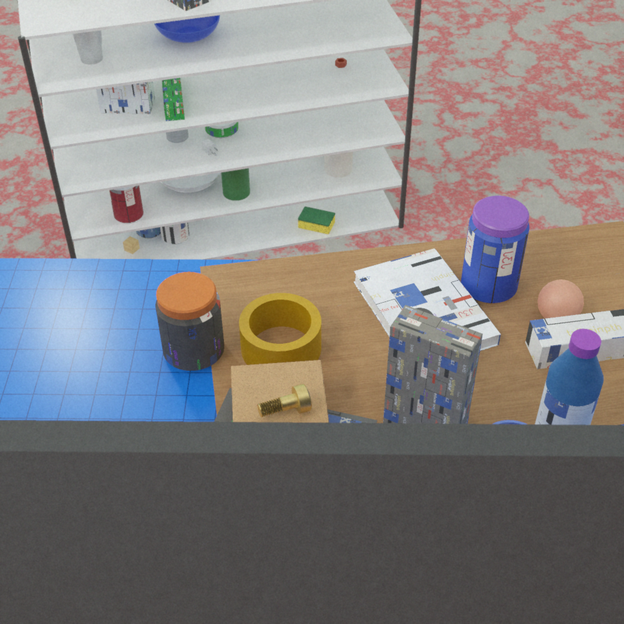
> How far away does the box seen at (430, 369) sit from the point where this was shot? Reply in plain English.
Roughly 0.981 m.
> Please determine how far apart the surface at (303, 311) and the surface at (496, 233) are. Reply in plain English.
0.255 m or so.
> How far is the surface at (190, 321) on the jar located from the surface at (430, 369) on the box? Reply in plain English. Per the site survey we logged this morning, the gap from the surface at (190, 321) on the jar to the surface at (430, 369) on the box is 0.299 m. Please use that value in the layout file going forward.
It's 0.299 m.
